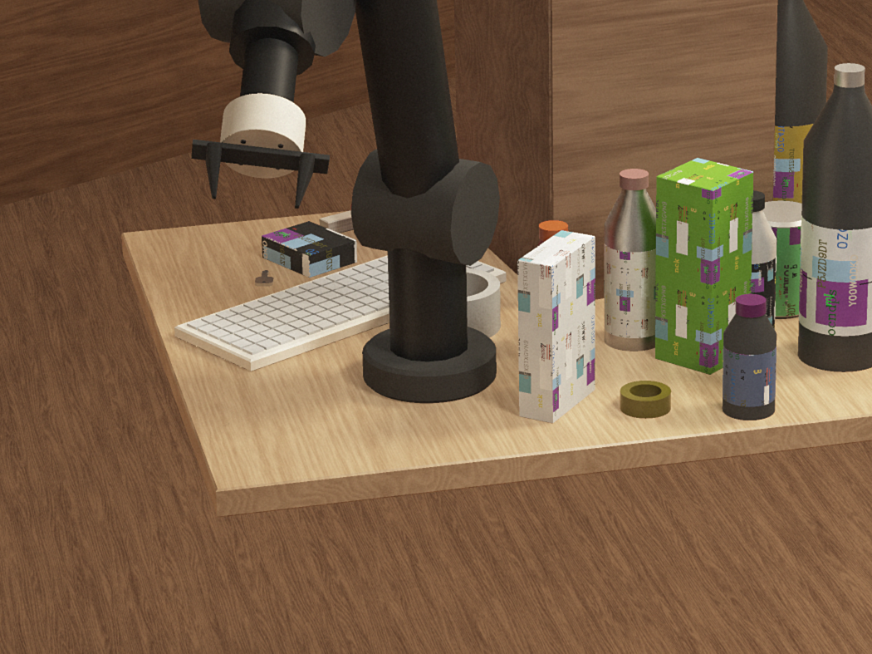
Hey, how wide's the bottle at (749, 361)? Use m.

0.05

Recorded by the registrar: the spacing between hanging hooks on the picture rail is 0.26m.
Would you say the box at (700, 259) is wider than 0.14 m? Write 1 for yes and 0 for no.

0

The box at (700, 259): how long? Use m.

0.22

